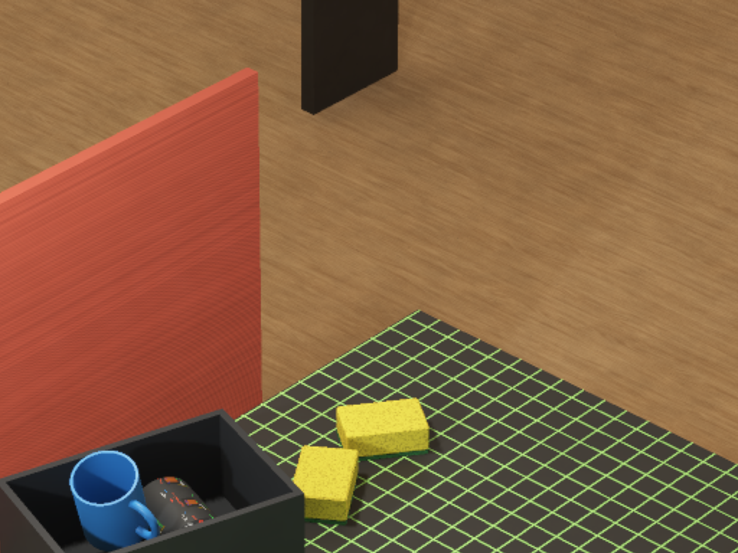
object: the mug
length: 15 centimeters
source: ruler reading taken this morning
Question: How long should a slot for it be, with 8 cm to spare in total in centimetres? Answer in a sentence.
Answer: Going by the figure you gave, it's 23 cm.

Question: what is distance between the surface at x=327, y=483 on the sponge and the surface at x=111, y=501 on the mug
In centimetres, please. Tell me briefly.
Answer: 36 cm

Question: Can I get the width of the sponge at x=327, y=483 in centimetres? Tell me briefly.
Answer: 10 cm wide.

